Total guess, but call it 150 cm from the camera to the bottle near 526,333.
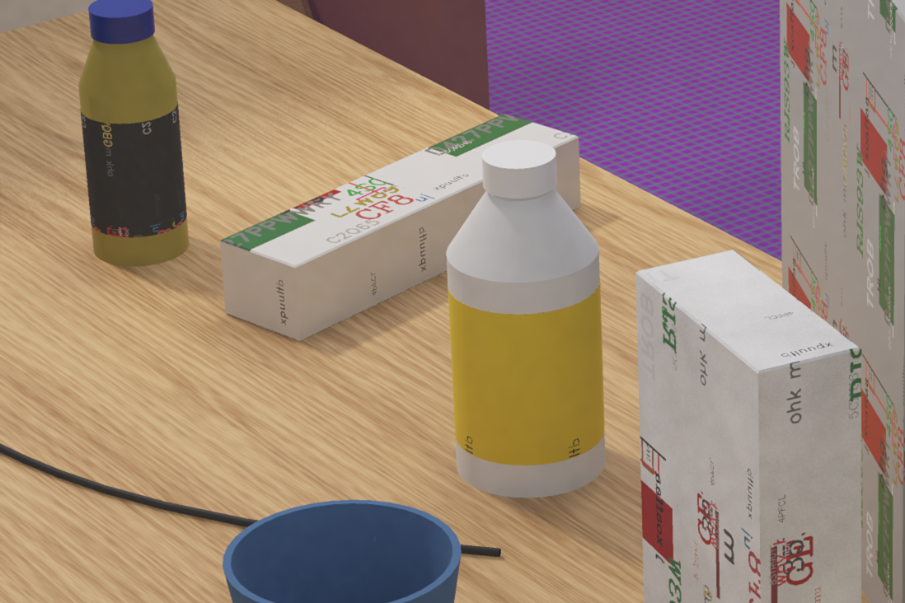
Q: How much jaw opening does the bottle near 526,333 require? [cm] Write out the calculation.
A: Depth ≈ 156.8 cm
Opposite edges: (449, 321), (601, 315)
Apparent span = sqrt((601 - 449)^2 + (321 - 315)^2) = 152 px
Focal length ≈ 3830 px
Actual span = depth * apparent span / focal length = 156.8 * 152 / 3830 = 6.2 cm
